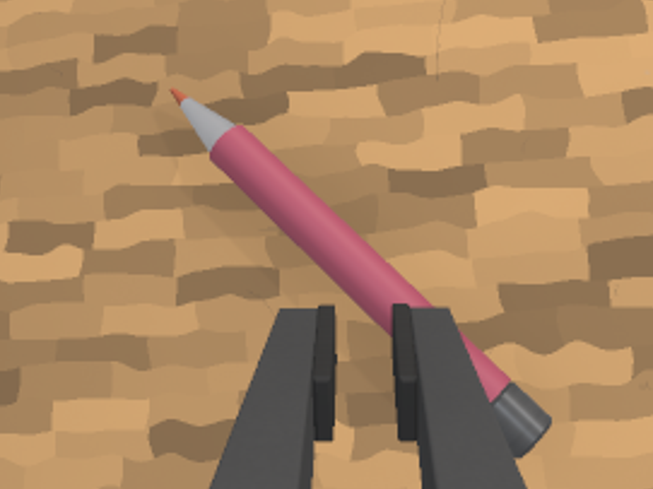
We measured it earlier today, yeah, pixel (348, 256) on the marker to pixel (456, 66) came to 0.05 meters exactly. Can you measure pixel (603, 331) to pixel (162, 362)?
0.092 meters
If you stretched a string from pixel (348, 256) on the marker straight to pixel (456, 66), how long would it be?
0.05 meters
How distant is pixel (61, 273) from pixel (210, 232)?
0.036 meters
